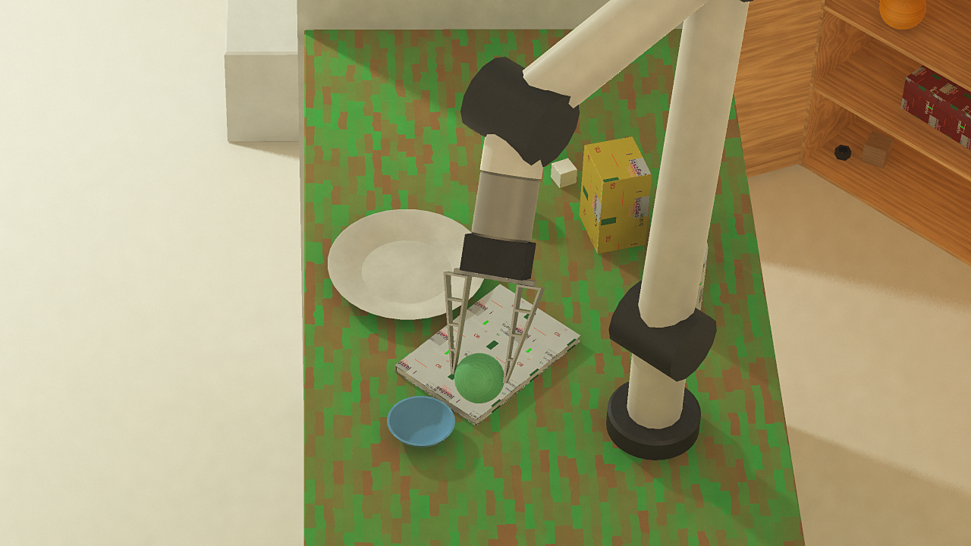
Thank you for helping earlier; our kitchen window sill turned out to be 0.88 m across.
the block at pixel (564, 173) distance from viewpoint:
4.05 m
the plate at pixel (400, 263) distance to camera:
3.94 m
